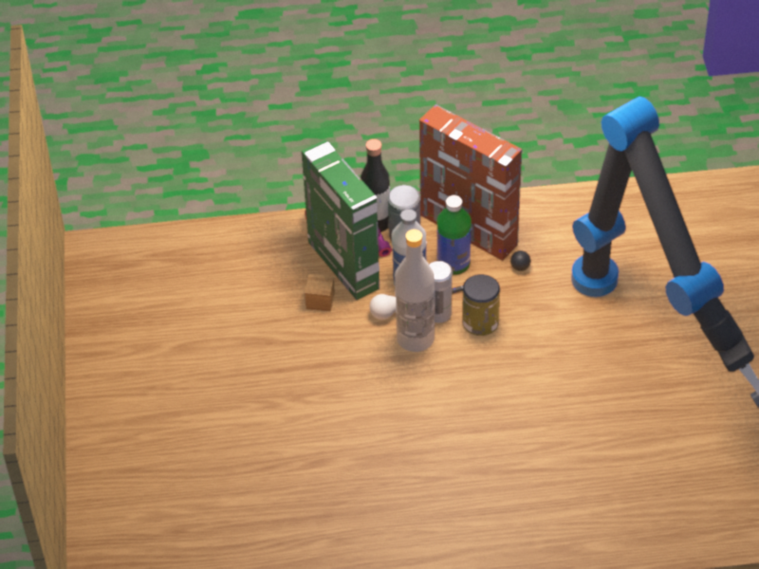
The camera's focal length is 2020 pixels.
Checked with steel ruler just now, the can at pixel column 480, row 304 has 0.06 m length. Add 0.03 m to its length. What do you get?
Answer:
0.09 m.
